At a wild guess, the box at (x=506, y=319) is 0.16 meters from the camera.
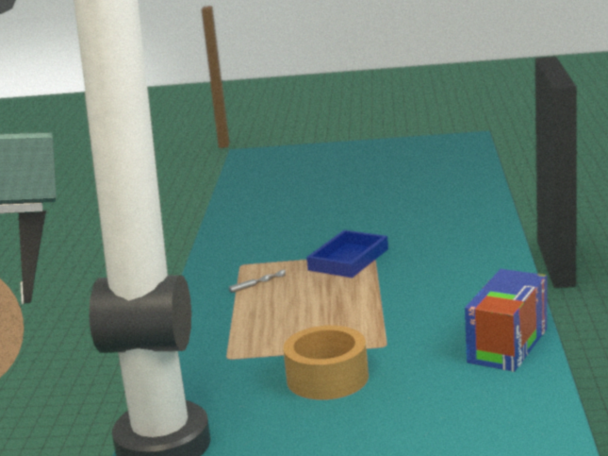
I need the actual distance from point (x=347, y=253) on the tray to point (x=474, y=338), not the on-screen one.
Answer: 0.4 meters
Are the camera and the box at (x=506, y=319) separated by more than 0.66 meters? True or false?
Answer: true
